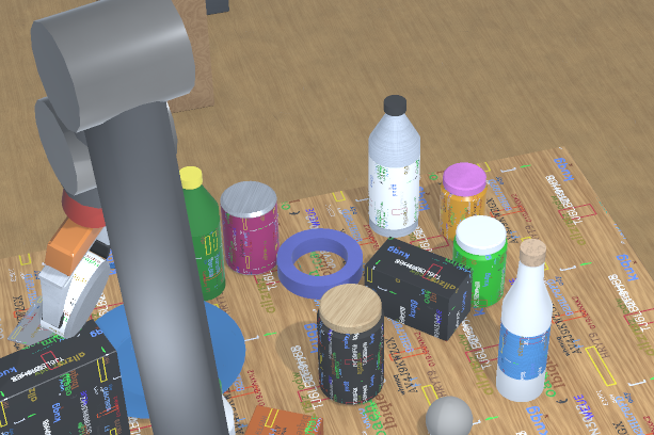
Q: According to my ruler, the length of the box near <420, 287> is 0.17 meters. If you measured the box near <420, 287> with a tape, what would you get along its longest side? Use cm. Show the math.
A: True size ~ 17.0 cm, as given
No estimate is needed, so the answer is 17.0 cm.
